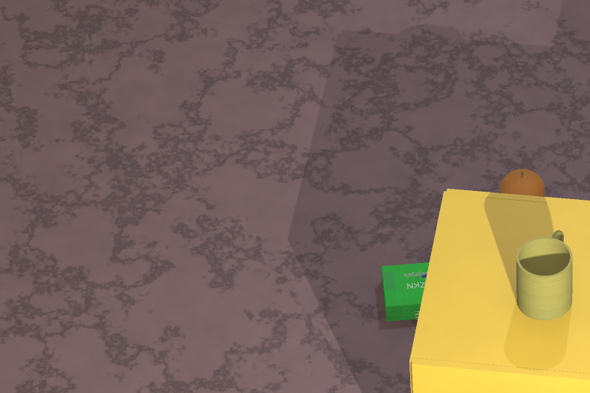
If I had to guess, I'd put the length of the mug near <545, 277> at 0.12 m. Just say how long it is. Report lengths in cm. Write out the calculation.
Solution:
Distance: about 385.1 cm
Edge pixels: (544, 237), (544, 320)
Size in pixels = 320 - 237 = 83 px
Focal length: about 3160 px
Physical size = distance * size in pixels / focal length = 385.1 * 83 / 3160 = 10.1 cm
